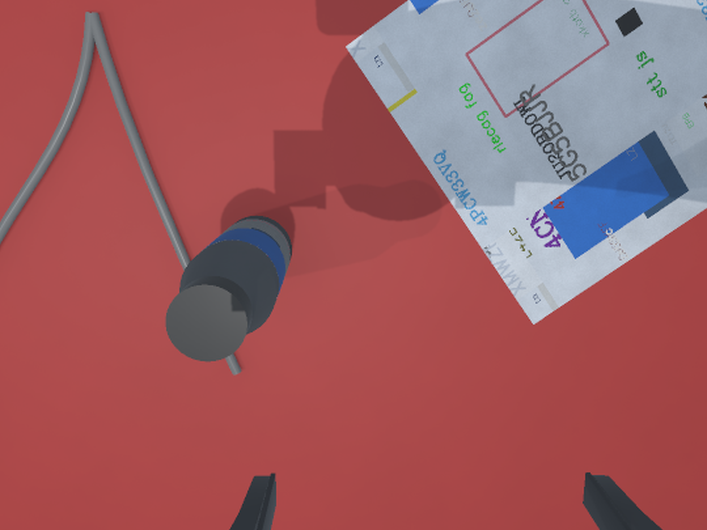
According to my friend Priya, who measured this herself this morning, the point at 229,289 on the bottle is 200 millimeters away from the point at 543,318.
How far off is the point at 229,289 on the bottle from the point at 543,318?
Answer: 200 millimeters
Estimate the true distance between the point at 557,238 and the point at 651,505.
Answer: 185 millimeters
